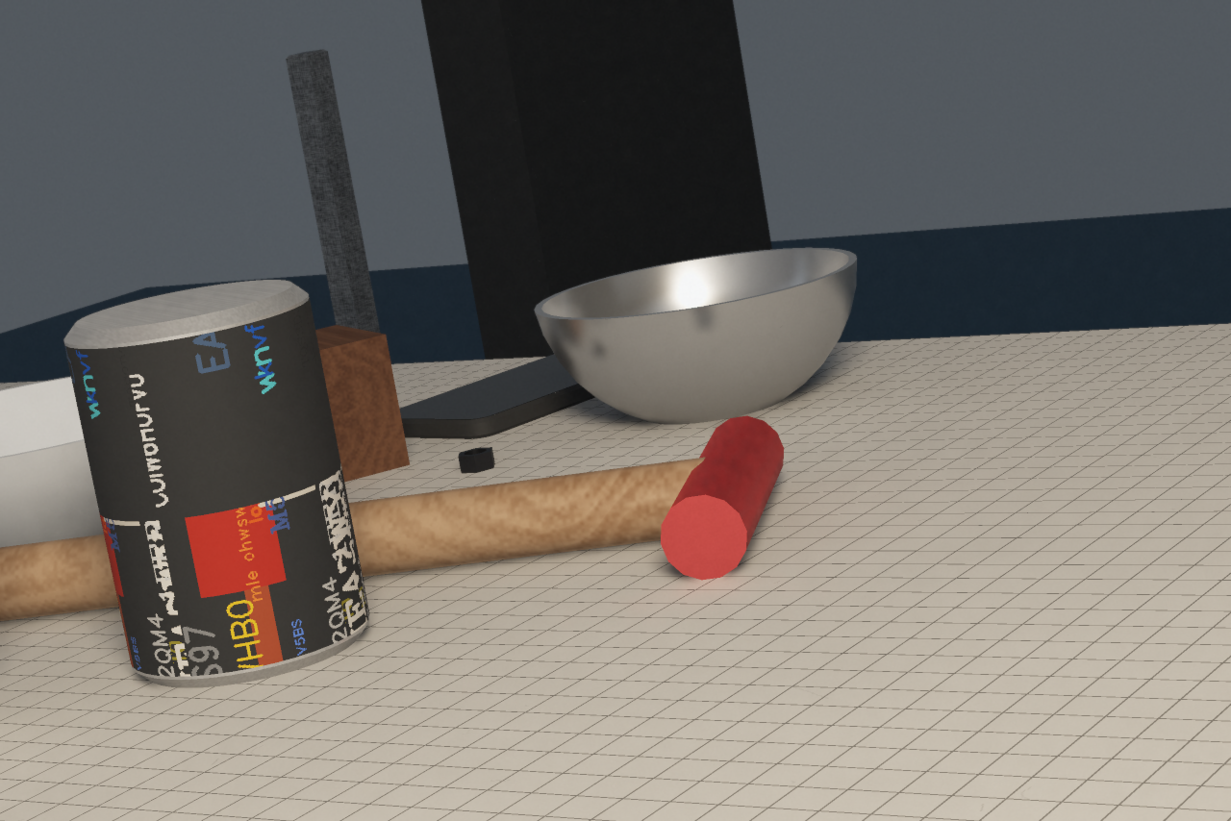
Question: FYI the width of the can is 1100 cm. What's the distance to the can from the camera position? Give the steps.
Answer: 1100 cm can't be right, so I'll go by the picture.
True span ≈ 7.2 cm
Edges: (99, 509), (339, 461)
Span in the image = √((339 - 99)² + (509 - 461)²) = 245 px
Focal length ≈ 2780 px
Depth = focal length · true span / span in the image = 2780 · 7.2 / 245 = 81.7 cm
